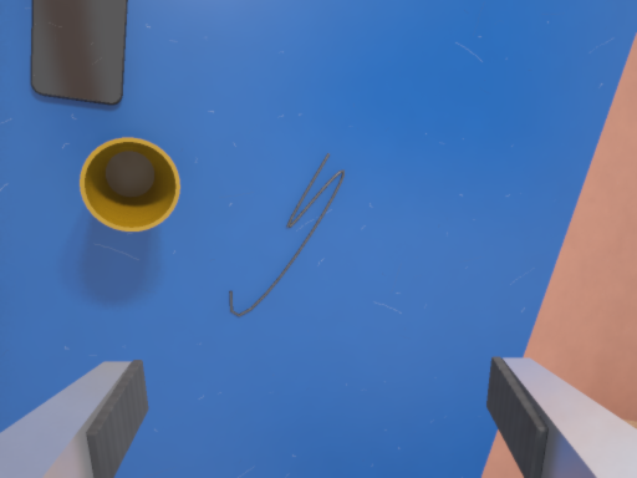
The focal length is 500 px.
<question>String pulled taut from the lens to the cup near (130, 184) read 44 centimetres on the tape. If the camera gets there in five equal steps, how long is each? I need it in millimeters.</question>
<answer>88mm.</answer>
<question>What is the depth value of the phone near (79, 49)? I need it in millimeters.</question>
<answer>402mm.</answer>
